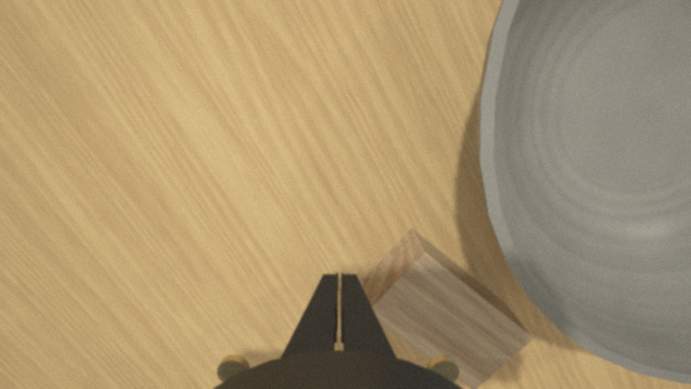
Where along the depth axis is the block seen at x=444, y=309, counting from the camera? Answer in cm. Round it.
11

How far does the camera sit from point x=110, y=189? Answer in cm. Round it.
12

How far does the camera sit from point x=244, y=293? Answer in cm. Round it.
14

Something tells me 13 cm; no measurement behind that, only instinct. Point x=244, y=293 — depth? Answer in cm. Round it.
14

